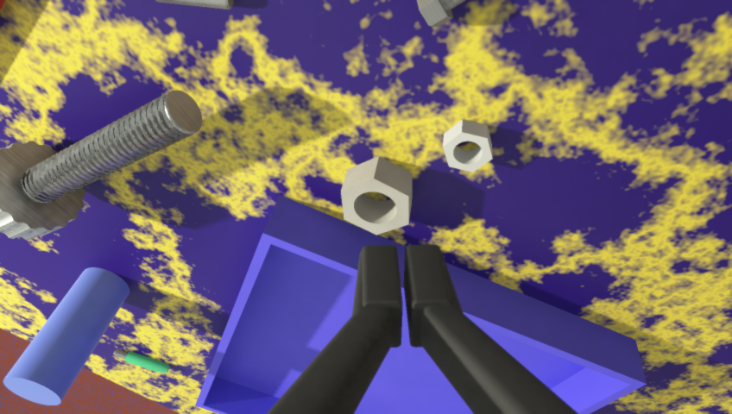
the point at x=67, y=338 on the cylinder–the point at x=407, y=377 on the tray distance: 22.8 cm
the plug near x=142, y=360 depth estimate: 42.2 cm
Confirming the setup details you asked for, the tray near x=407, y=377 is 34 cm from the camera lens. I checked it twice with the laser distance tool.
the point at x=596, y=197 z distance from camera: 21.5 cm
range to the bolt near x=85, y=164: 20.9 cm
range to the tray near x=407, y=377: 34 cm
